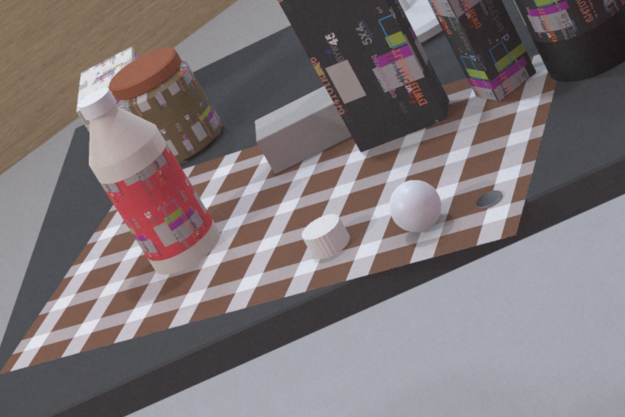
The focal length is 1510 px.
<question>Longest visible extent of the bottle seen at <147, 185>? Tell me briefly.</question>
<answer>I'd say 17.2 cm.</answer>
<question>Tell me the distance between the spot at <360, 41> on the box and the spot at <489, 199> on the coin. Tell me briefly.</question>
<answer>Somewhere around 21.2 cm.</answer>
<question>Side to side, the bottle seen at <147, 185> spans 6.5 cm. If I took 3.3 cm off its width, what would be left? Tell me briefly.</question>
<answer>It works out to 3.2 cm.</answer>
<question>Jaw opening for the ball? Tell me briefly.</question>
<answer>3.9 cm</answer>
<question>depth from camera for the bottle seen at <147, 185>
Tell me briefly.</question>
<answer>126.4 cm.</answer>
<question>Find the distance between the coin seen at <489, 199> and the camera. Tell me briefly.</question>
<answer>Depth: 114.3 cm.</answer>
